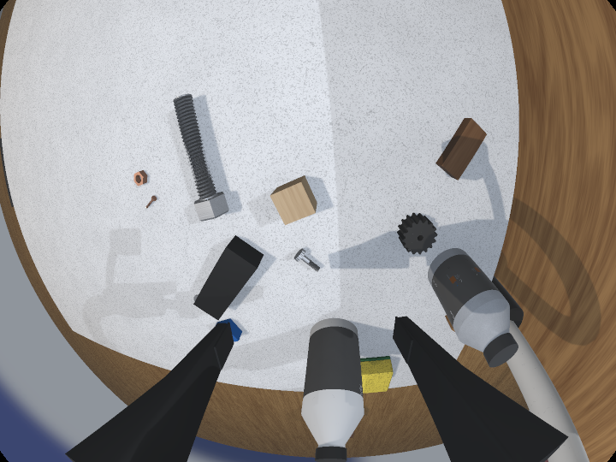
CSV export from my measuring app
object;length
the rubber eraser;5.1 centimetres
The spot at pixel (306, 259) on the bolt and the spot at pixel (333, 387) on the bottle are 14 centimetres apart.
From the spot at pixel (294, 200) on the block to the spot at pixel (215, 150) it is 10 centimetres.
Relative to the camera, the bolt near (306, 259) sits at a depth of 24 centimetres.
